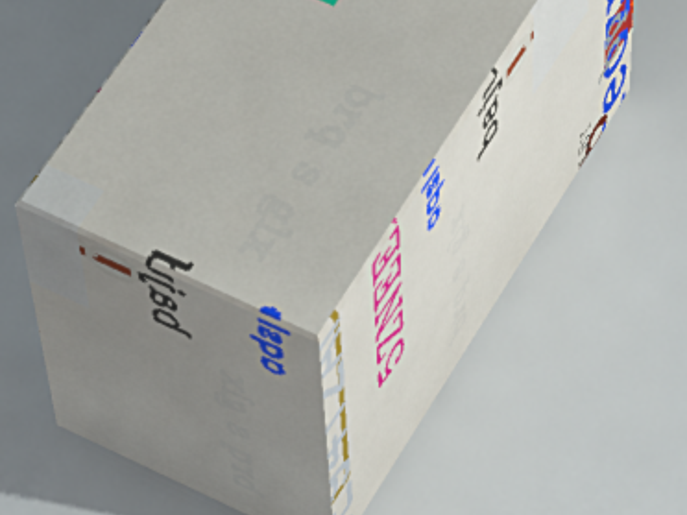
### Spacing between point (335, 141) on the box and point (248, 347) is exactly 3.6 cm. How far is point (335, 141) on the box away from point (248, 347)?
3.6 cm.

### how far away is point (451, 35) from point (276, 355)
6.2 cm.

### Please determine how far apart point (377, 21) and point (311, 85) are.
1.7 cm.

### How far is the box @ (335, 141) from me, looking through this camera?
60 cm.

